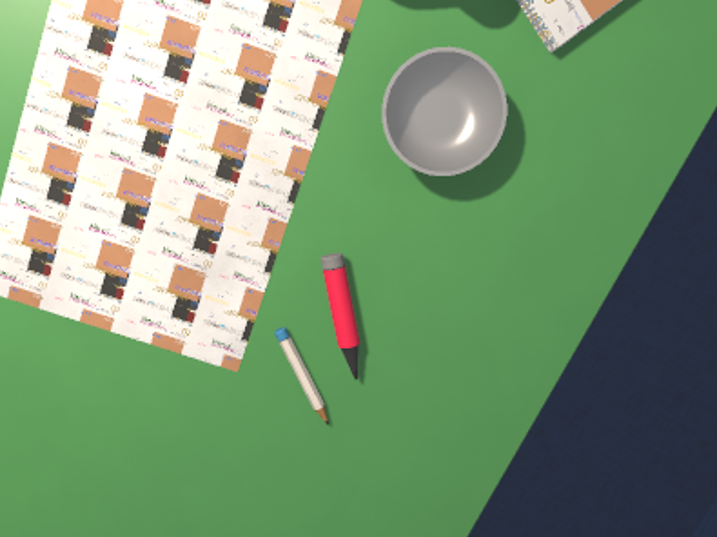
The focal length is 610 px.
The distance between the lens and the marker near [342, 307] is 18.1 inches.
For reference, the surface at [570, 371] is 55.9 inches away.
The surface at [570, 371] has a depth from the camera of 55.9 inches.
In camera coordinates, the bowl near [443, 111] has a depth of 17.9 inches.
